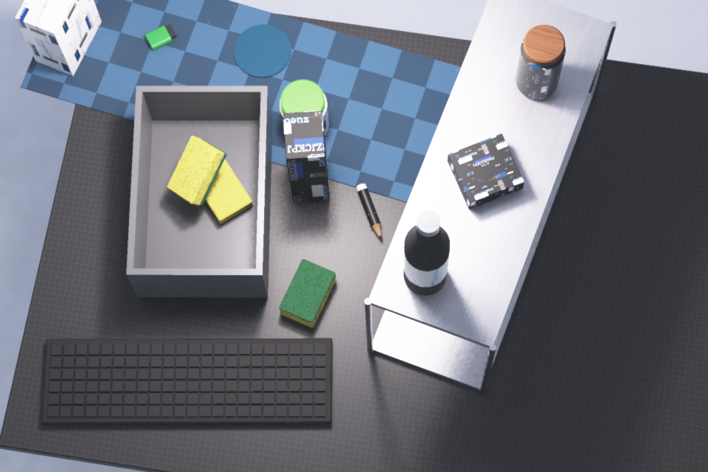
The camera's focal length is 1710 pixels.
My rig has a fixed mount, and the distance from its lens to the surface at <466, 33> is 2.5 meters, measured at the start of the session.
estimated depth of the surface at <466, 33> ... 2.5 meters.
